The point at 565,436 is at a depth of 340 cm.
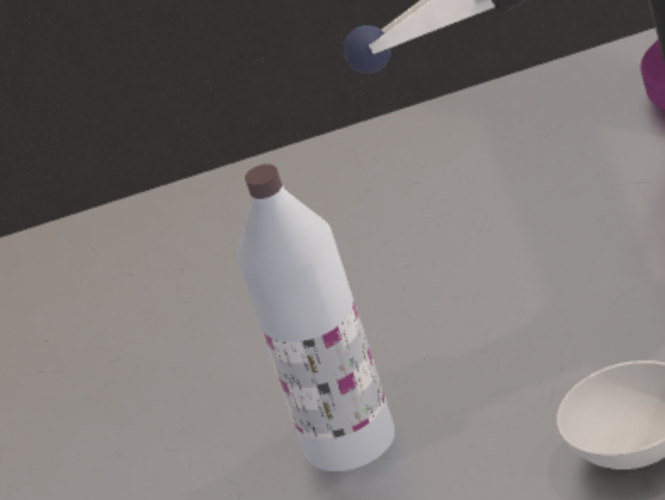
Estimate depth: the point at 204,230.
388 cm.

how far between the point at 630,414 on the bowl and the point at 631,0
It comes to 217 cm.

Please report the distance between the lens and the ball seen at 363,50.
The camera is 338 cm from the ball seen at 363,50.

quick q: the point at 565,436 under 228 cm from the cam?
no

